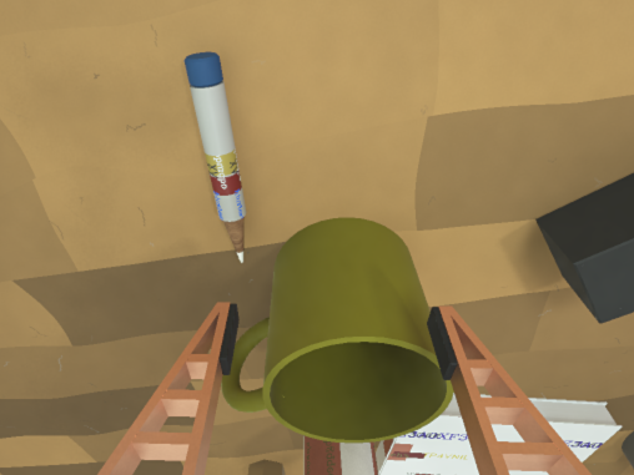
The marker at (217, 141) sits 16 cm from the camera.
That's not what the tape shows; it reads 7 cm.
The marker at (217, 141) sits 7 cm from the camera.
